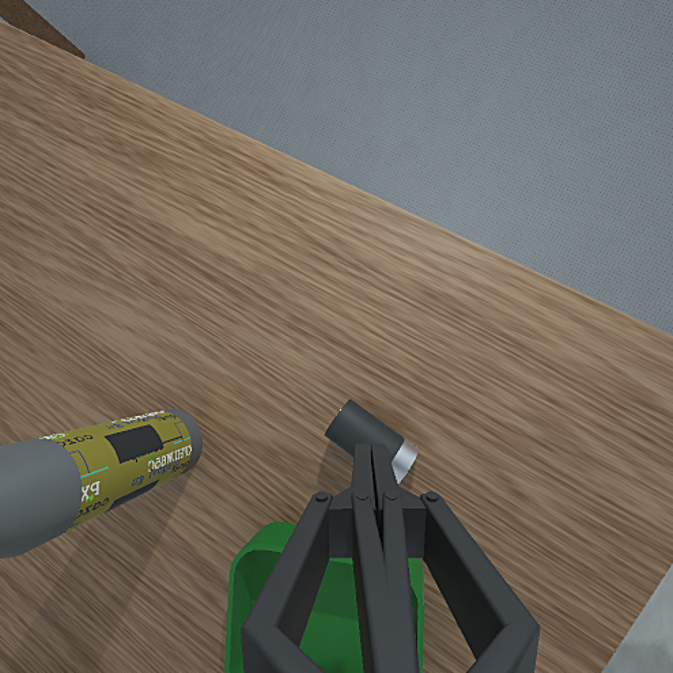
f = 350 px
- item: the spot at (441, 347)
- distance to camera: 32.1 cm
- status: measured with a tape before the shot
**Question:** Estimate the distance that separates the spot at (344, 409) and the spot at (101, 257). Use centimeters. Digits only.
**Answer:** 33.6

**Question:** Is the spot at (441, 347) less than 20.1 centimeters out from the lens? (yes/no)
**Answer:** No

